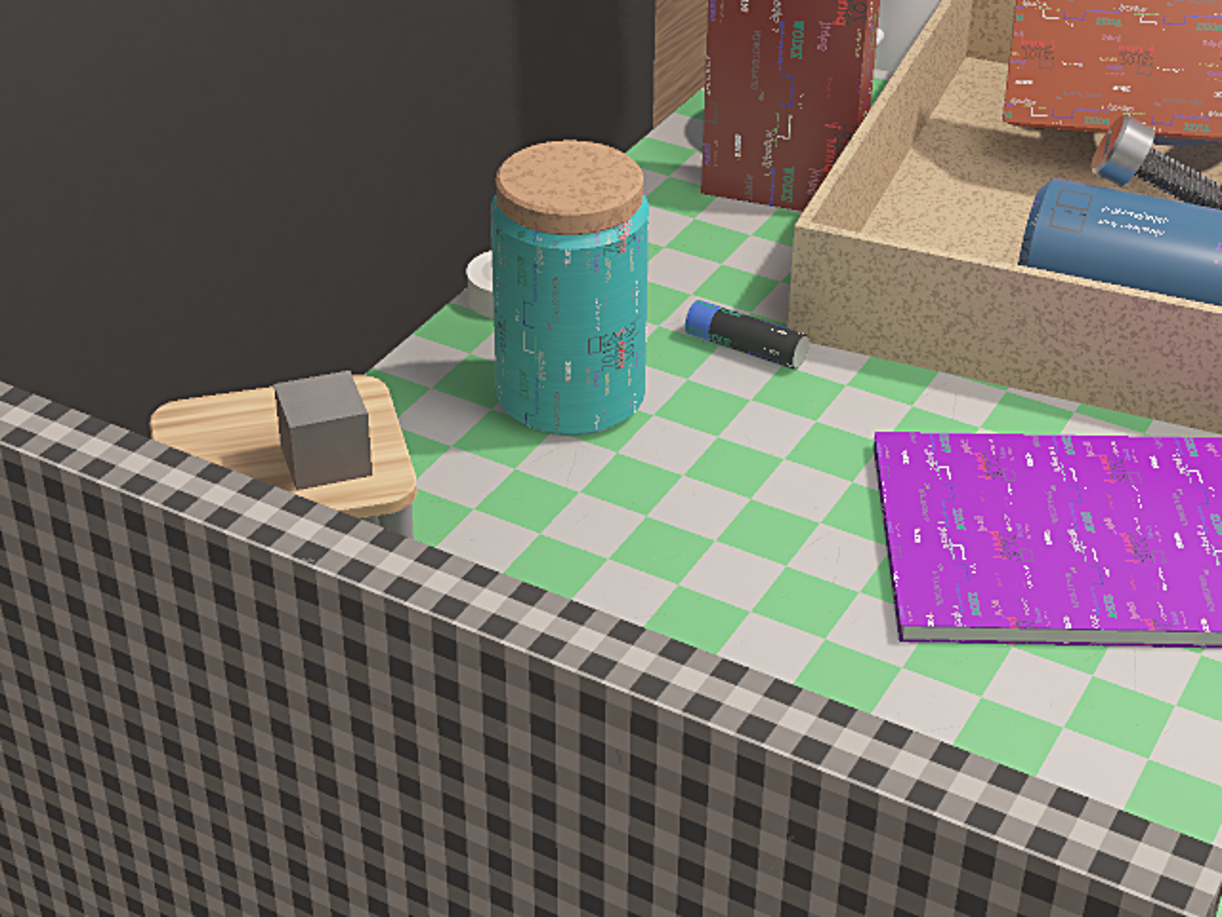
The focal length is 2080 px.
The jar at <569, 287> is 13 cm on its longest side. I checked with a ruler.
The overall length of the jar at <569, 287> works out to 13 cm.
